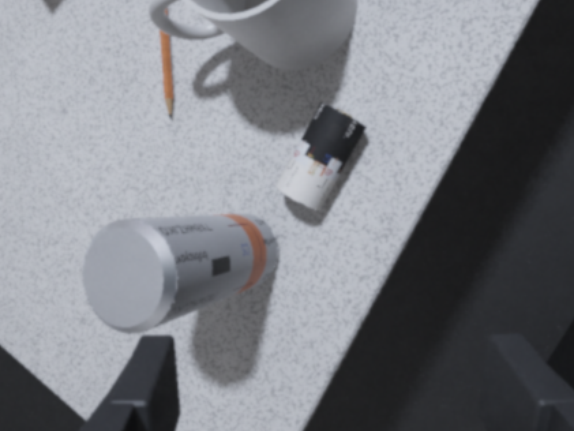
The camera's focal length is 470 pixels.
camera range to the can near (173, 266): 20.8 centimeters
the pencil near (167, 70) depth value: 35 centimeters
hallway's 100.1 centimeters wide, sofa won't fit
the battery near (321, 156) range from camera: 28.5 centimeters
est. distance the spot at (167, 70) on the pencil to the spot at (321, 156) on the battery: 14.9 centimeters
